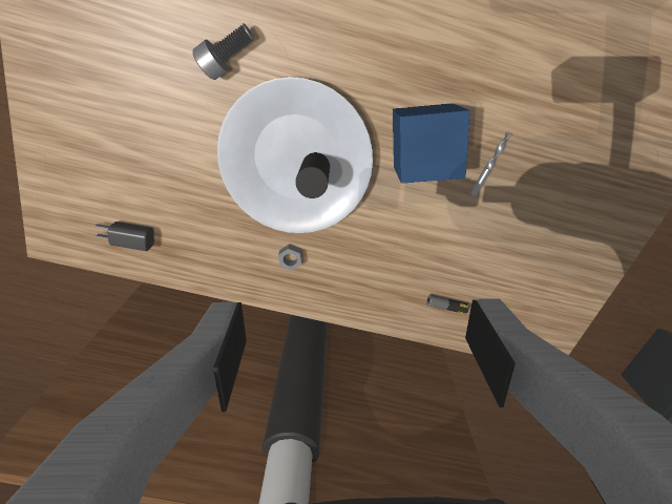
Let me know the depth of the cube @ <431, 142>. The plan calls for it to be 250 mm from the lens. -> 339 mm
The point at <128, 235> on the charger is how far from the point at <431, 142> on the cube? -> 337 mm
